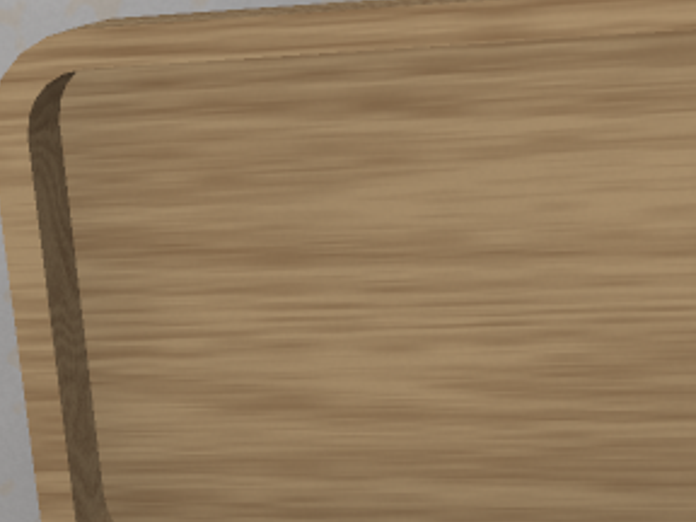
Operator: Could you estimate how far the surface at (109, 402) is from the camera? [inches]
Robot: 6.9
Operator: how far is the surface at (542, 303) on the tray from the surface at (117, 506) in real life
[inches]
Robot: 2.9
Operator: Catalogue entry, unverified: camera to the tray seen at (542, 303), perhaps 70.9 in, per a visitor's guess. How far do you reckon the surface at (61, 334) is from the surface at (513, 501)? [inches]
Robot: 2.8
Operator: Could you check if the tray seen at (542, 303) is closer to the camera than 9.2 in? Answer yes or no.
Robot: Yes
